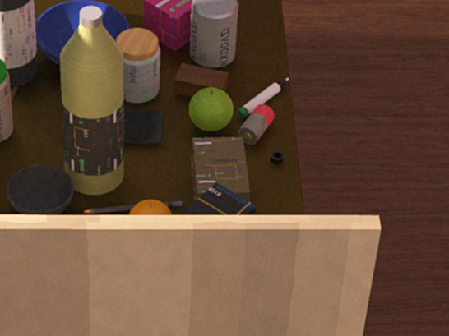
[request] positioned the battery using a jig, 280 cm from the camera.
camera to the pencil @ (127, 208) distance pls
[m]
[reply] 2.68
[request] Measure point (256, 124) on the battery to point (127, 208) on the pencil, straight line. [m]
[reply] 0.3
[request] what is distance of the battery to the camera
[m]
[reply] 2.8
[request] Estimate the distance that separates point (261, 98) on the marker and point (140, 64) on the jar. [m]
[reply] 0.25
